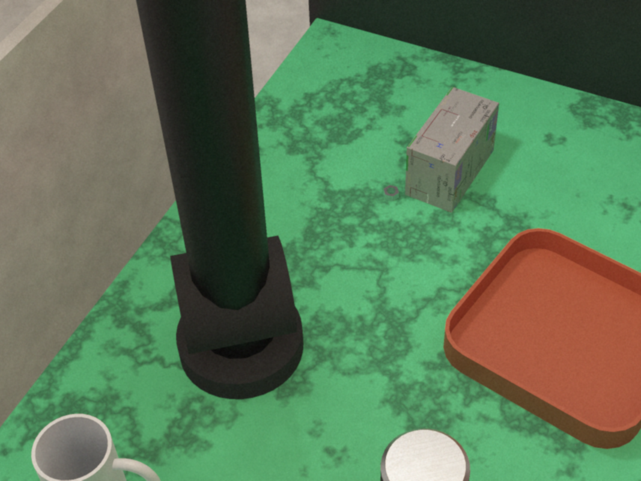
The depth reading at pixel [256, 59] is 270.1 cm.
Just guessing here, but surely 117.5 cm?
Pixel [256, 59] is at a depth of 270.1 cm.
